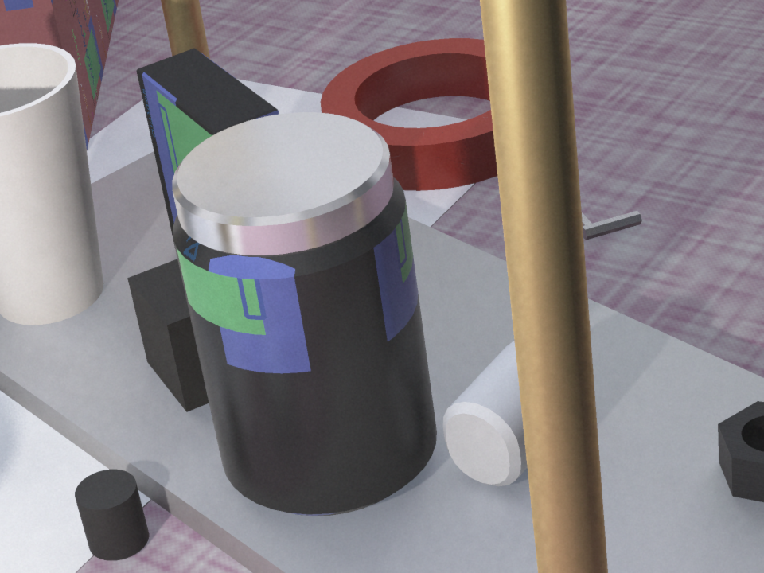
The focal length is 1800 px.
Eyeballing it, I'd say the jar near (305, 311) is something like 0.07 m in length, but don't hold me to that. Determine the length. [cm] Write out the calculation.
Distance from the camera ≈ 62.0 cm
Opposite edges: (272, 115), (338, 513)
Size in the image = sqrt((338 - 272)^2 + (513 - 115)^2) = 403 px
True size = distance from the camera * size in the image / focal length = 62.0 * 403 / 1800 = 13.9 cm
